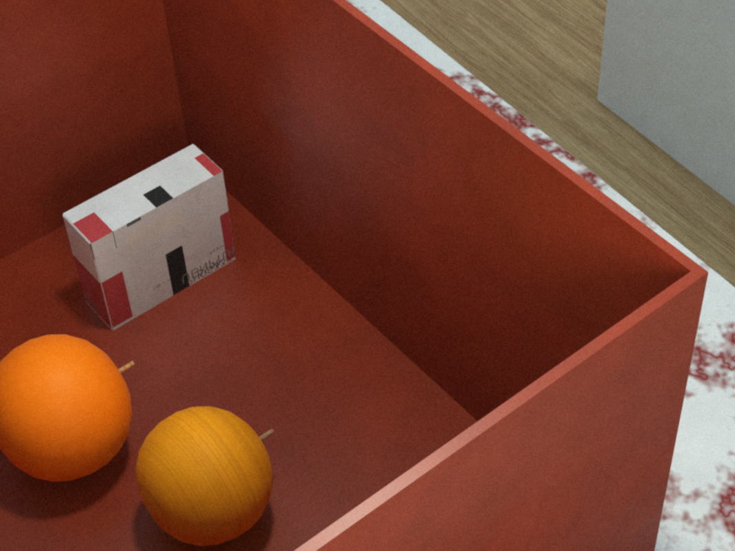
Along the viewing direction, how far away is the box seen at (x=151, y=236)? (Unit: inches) Roughly 32.1 inches.
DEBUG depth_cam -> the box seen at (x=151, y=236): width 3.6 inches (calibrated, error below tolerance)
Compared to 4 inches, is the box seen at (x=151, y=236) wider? No
